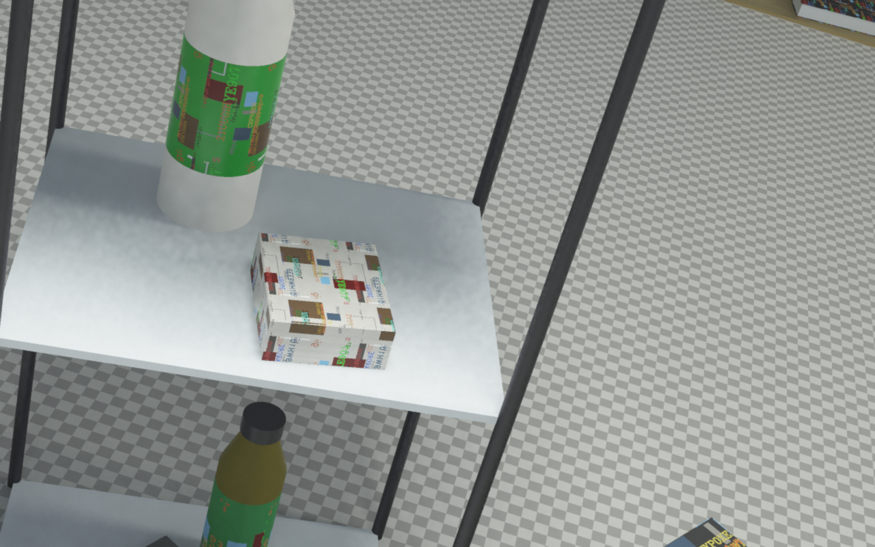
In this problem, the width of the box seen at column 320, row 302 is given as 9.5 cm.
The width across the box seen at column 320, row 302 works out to 9.5 cm.
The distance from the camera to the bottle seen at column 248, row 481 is 129.1 cm.
